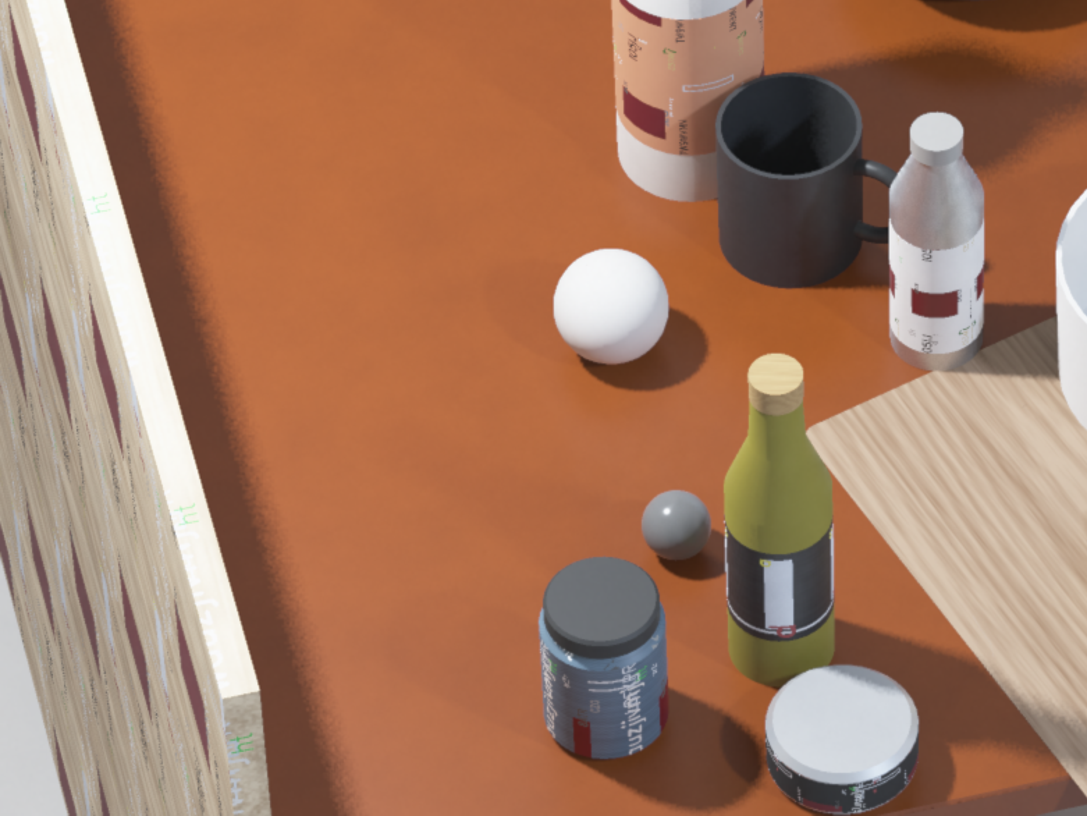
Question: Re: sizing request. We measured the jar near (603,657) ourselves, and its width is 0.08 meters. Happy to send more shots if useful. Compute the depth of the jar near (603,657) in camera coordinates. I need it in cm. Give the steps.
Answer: Real size = 8.0 cm (given)
Opposite edges: (541, 660), (665, 655)
Apparent size = sqrt((665 - 541)^2 + (660 - 655)^2) = 124 px
Focal length ≈ 8540 px
Distance from the camera = focal length * real size / apparent size = 8540 * 8.0 / 124 = 551.0 cm
